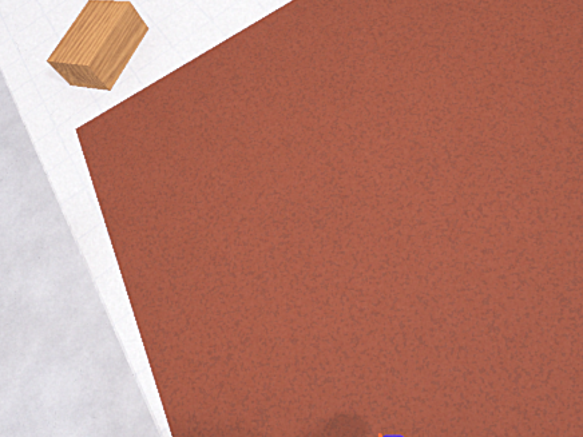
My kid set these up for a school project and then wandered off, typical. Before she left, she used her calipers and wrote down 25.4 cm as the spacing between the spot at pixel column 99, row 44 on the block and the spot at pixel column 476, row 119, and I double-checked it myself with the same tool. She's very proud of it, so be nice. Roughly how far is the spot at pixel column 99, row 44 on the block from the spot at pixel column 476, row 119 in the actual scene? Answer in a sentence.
It comes to 25.4 cm.
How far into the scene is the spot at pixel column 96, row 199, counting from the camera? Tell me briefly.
32.8 cm from the camera.
